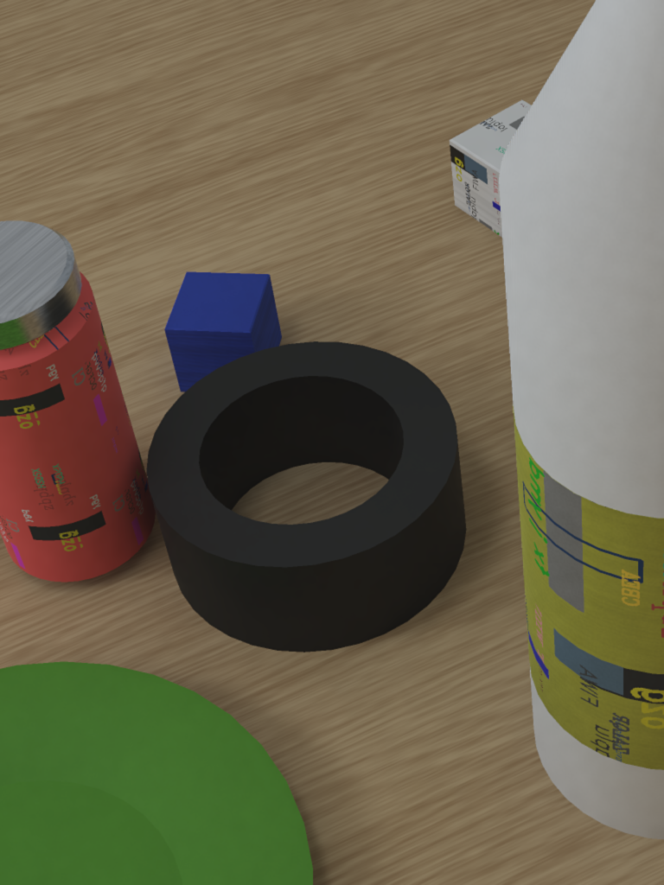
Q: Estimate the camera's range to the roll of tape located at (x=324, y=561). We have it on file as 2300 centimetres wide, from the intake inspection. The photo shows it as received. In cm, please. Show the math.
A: 2300 centimetres can't be right, so I'll go by the picture.
True span: about 11.1 cm
Edges: (155, 512), (461, 481)
Span in pixels = sqrt((461 - 155)^2 + (512 - 481)^2) = 308 px
Focal length: about 1670 px
Distance = focal length * true span / span in pixels = 1670 * 11.1 / 308 = 60.2 cm
